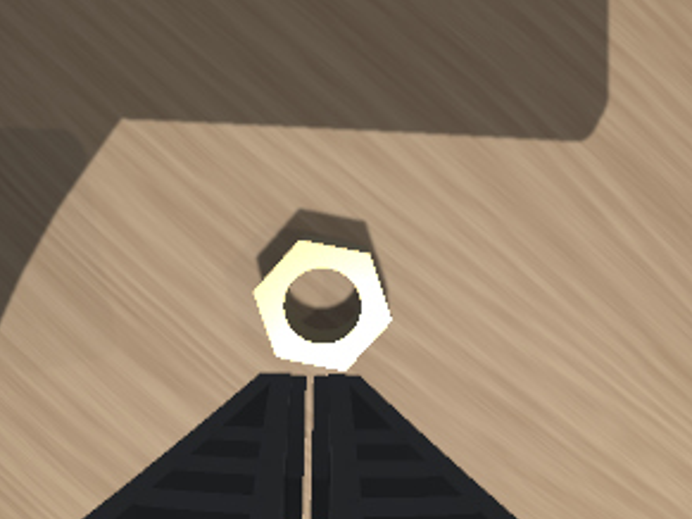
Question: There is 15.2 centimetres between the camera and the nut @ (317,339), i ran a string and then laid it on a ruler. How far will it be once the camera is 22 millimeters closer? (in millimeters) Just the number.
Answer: 130

